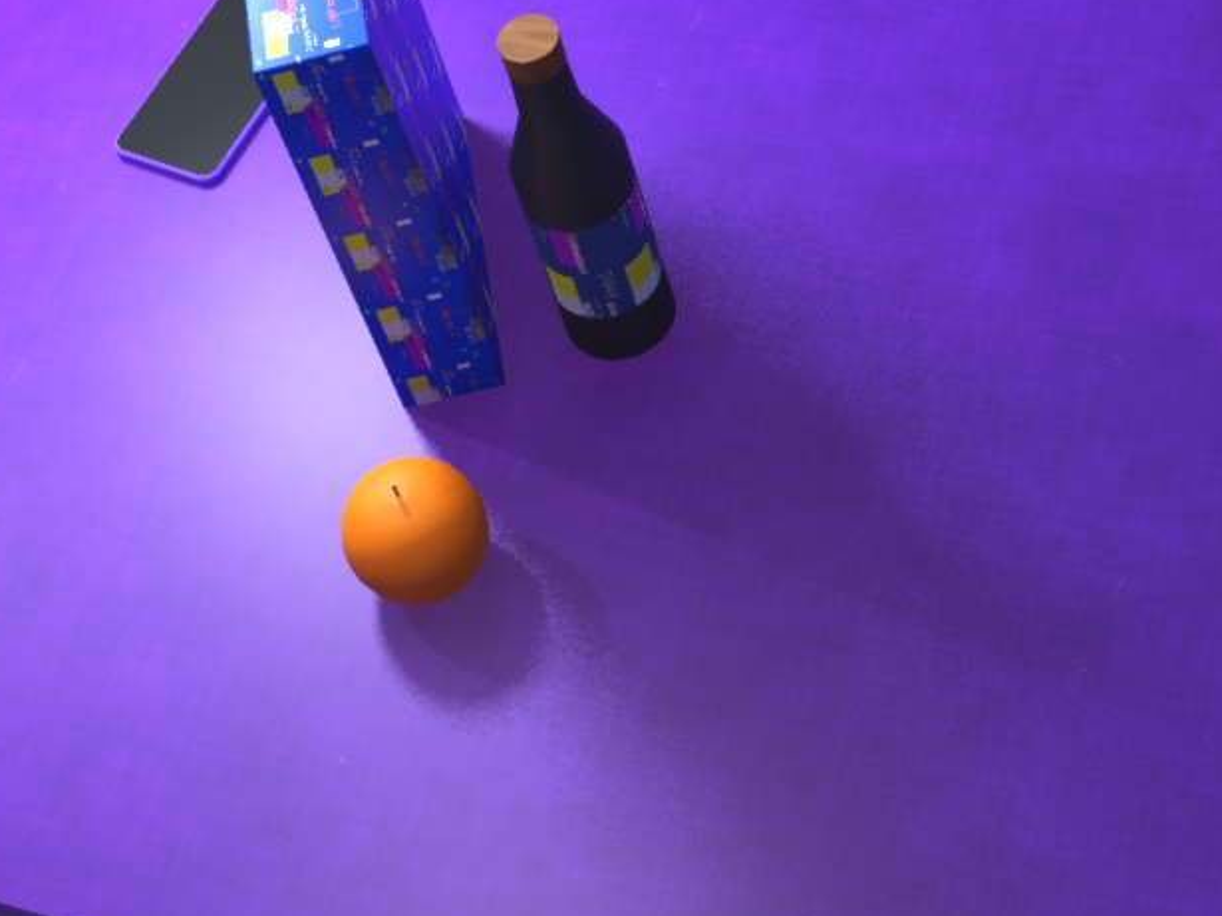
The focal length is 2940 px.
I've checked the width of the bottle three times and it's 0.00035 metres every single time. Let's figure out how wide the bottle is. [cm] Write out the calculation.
0.00035 metres can't be right, so I'll go by the picture.
Depth ≈ 145.7 cm
Endpoints: (520, 205), (632, 168)
Size in pixels = √((632 - 520)² + (205 - 168)²) = 118 px
True size = depth · size in pixels / focal length = 145.7 · 118 / 2940 = 5.8 cm
